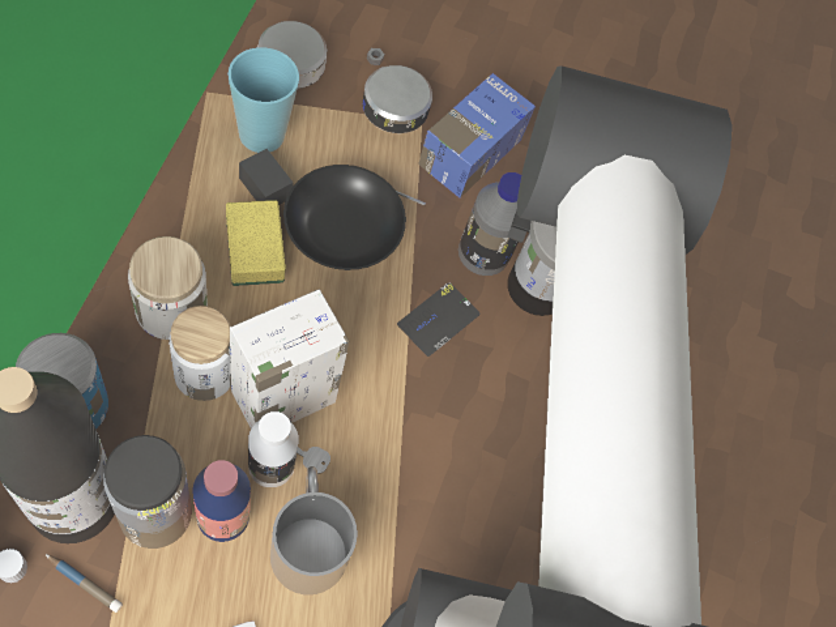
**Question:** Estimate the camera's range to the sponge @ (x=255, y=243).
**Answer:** About 115cm from the camera.

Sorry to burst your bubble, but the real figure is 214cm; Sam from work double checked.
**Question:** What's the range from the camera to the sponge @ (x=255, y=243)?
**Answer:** The depth is 214cm.

